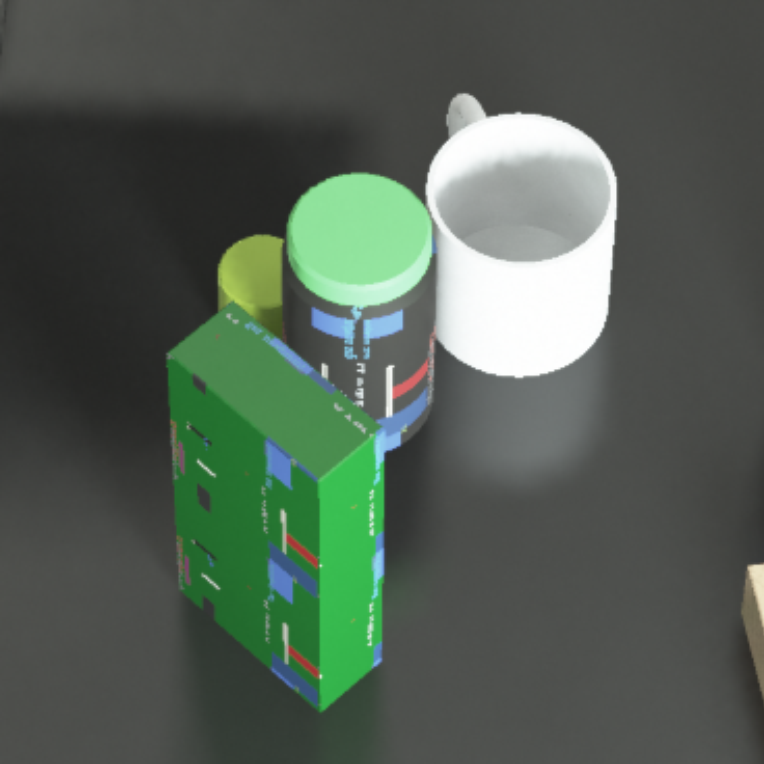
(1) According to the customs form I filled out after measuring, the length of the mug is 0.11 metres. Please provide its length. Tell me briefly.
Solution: Based on your figure, 0.11 metres.
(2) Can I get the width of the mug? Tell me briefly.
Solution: 0.07 metres wide.
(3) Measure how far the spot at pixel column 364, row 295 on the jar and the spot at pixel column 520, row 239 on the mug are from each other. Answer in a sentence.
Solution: I get 0.17 metres.
